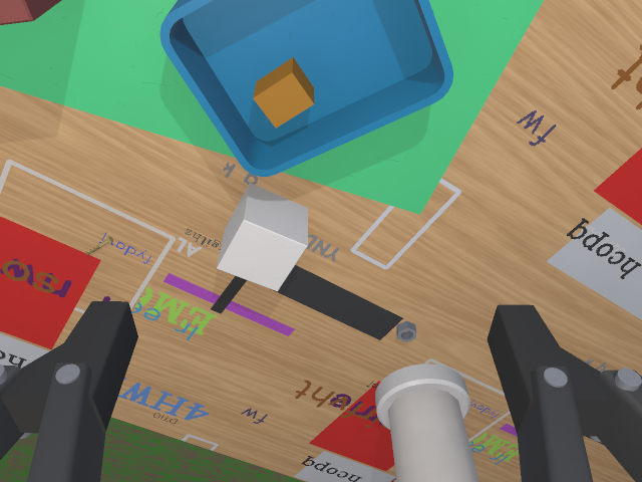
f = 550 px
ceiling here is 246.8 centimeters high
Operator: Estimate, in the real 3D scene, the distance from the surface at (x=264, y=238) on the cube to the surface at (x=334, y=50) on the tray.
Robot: In the real scene, the surface at (x=264, y=238) on the cube and the surface at (x=334, y=50) on the tray are separated by 12.6 centimeters, point to point.
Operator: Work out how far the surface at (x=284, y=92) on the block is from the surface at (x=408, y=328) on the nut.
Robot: From the surface at (x=284, y=92) on the block to the surface at (x=408, y=328) on the nut it is 24.3 centimeters.
